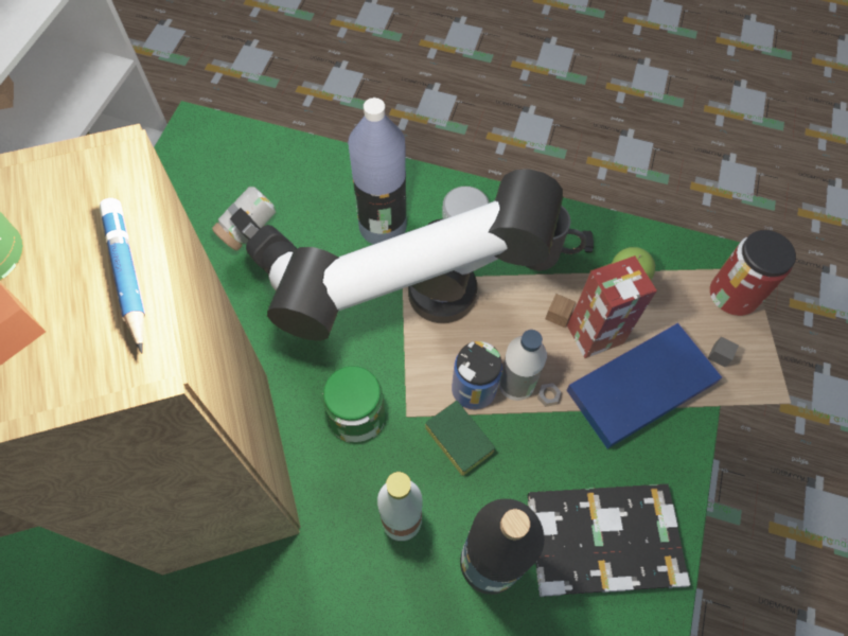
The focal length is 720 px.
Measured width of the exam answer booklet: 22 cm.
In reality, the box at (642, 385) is 11.4 cm wide.
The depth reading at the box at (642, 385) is 116.1 cm.
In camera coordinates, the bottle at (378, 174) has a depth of 112.3 cm.
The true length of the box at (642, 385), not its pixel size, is 22.7 cm.
